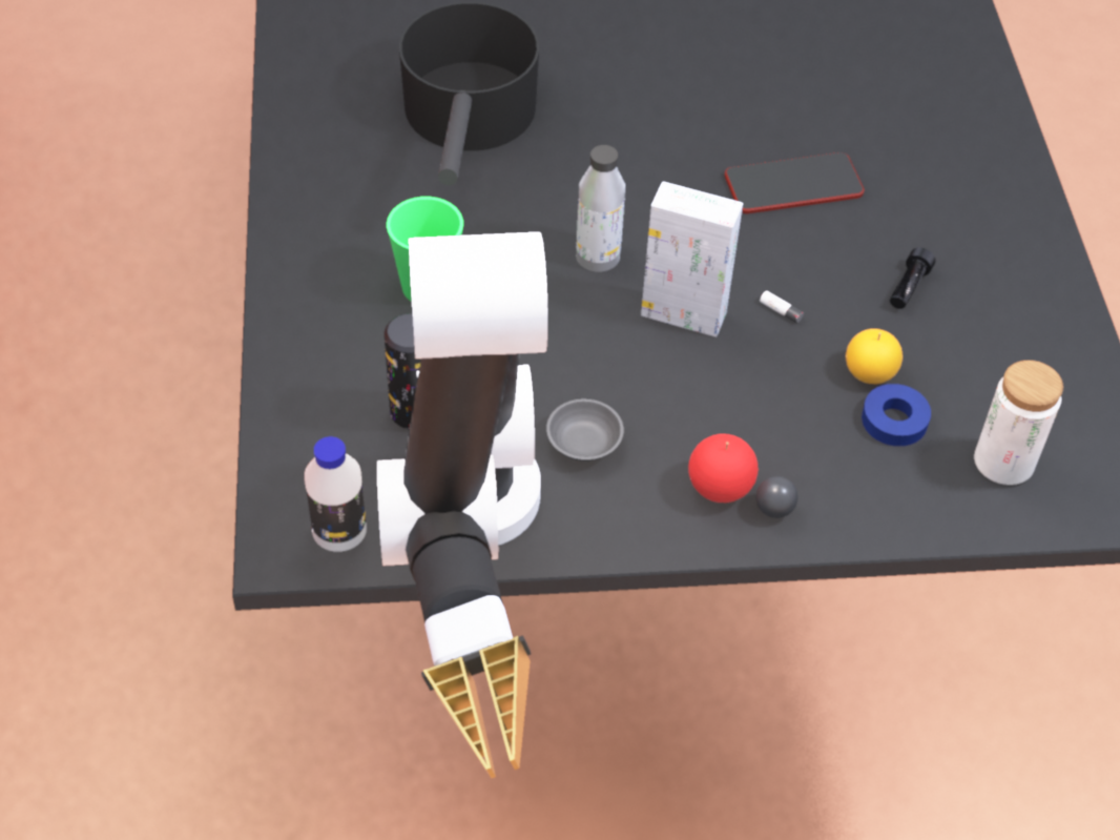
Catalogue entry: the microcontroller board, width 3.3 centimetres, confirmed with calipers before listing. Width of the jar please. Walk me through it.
Distance ≈ 177.4 cm
Edge pixels: (989, 412), (1048, 432)
Apparent size = √((1048 − 989)² + (432 − 412)²) = 62 px
Focal length ≈ 1760 px
True size = distance × apparent size / focal length = 177.4 × 62 / 1760 = 6.2 cm
